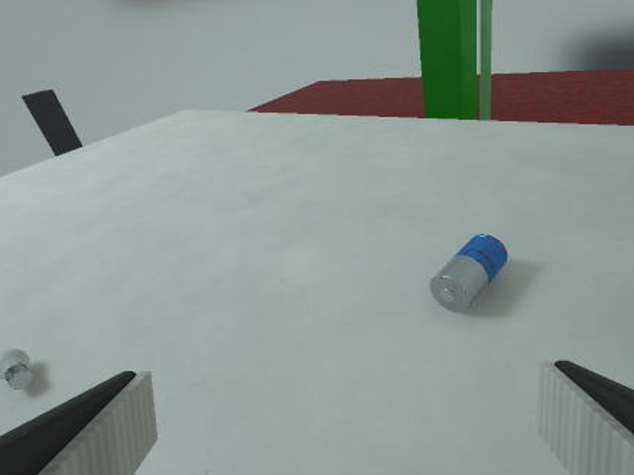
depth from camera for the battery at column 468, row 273 22.2 cm.
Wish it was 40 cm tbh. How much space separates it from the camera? 22.2 cm.
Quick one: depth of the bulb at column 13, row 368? 25.1 cm.
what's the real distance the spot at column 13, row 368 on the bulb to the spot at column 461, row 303 27.7 cm.
